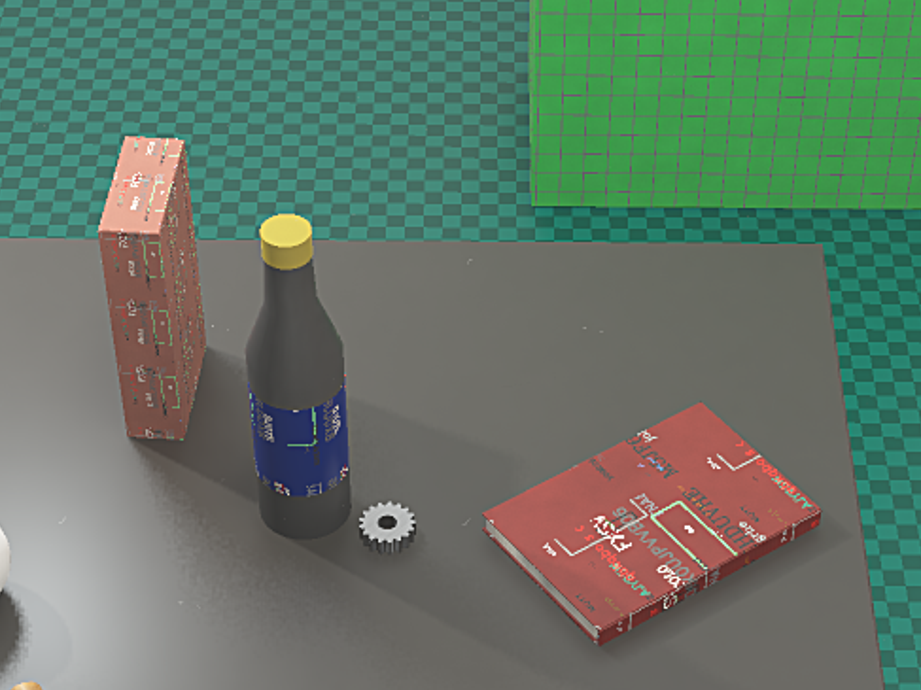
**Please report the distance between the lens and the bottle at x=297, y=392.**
149 centimeters.

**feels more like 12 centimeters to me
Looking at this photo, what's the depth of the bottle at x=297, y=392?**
149 centimeters.

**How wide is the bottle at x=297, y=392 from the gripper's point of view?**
6 centimeters.

